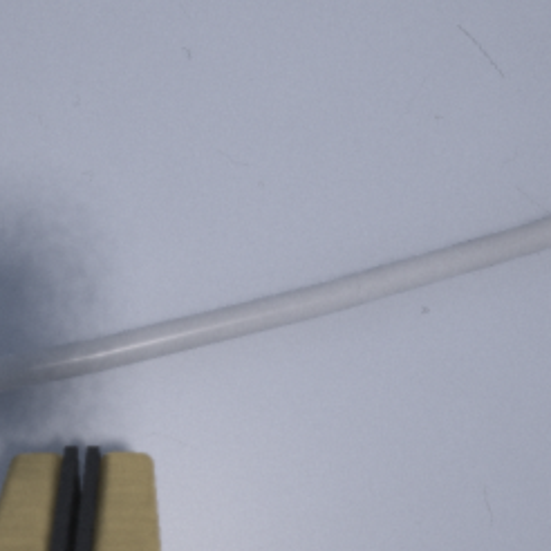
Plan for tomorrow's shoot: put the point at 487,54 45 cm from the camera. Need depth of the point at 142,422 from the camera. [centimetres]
11.7 cm

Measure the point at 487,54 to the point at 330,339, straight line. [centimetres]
5.2 cm

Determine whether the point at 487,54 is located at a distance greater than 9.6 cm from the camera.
yep

